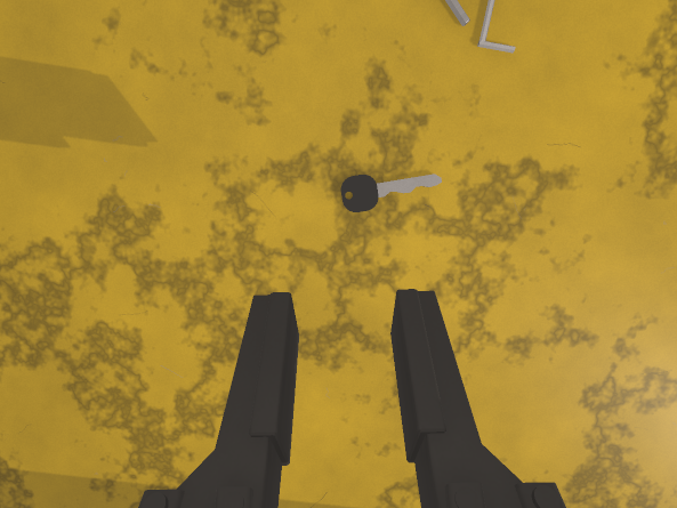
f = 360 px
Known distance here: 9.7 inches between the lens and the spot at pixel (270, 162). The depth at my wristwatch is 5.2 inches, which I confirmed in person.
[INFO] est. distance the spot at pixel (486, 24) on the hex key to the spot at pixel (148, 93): 8.8 inches
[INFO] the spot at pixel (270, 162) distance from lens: 9.7 inches
